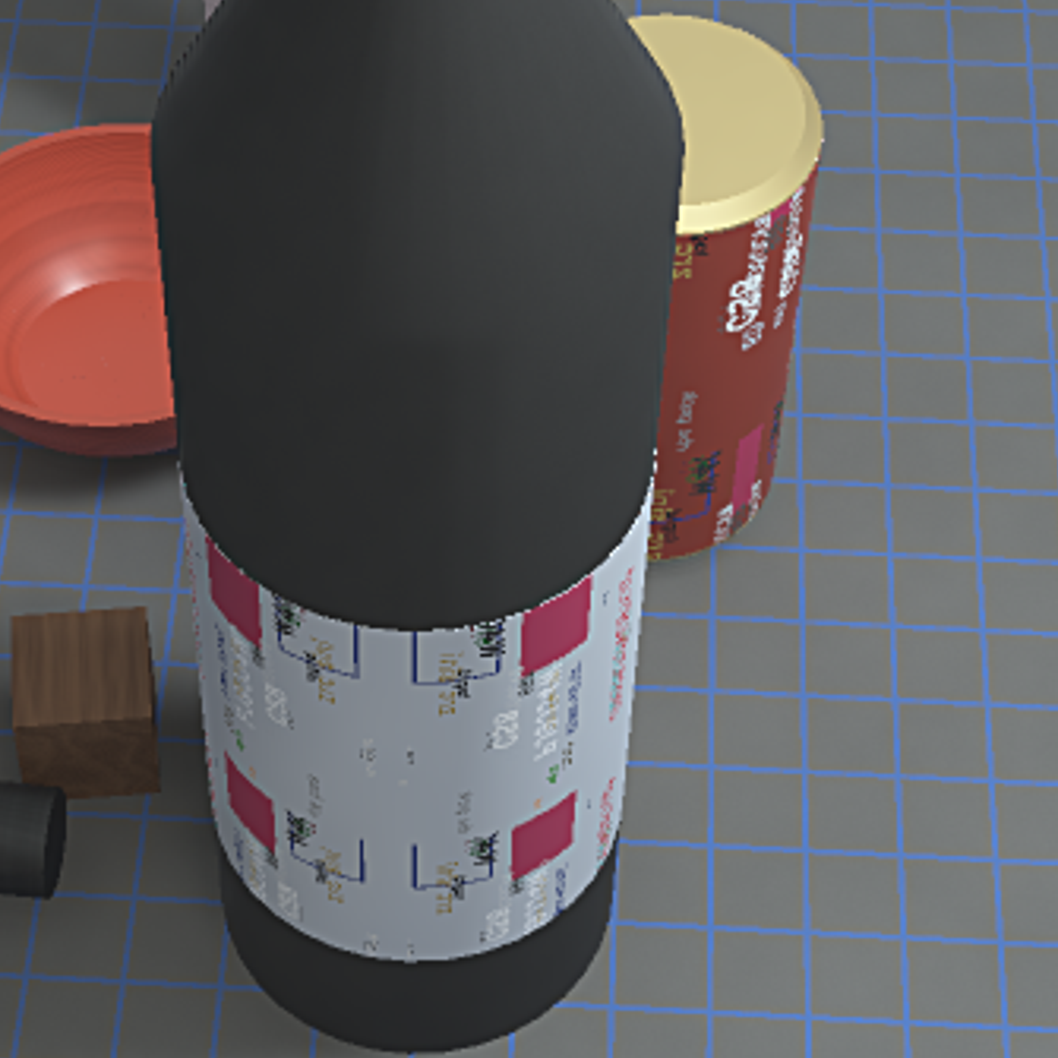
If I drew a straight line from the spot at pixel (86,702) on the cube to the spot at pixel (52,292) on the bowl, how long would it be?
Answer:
0.148 m
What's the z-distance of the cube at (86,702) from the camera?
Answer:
0.696 m
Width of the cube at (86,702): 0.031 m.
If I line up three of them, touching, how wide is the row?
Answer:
0.093 m
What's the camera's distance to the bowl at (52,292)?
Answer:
0.812 m
